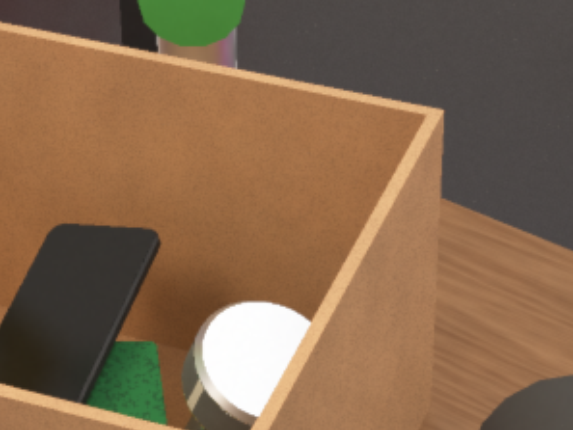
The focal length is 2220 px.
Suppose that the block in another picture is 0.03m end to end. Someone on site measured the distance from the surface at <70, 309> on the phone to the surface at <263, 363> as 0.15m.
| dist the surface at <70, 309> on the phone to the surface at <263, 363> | 0.15m. |
